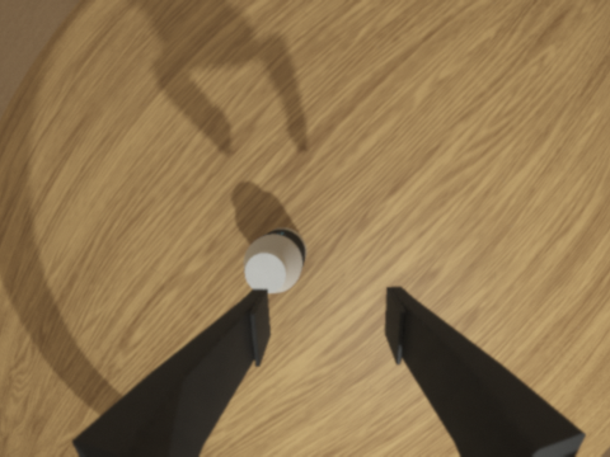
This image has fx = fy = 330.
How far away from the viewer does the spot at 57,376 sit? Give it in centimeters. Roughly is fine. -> around 38cm
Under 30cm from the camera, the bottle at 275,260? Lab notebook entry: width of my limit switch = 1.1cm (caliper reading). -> yes
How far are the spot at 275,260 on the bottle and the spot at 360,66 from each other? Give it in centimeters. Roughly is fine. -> around 22cm
